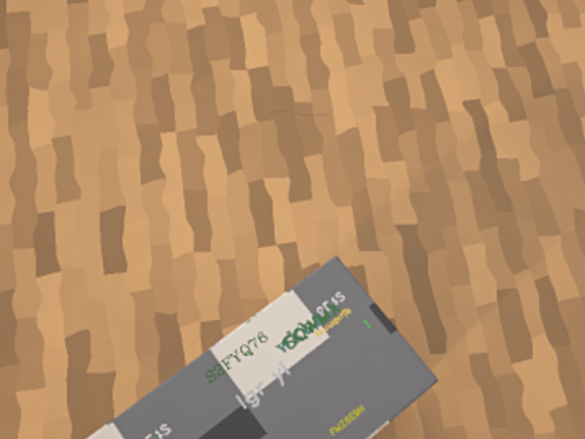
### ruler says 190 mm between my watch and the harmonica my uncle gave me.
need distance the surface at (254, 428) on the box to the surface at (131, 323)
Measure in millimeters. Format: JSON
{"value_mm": 108}

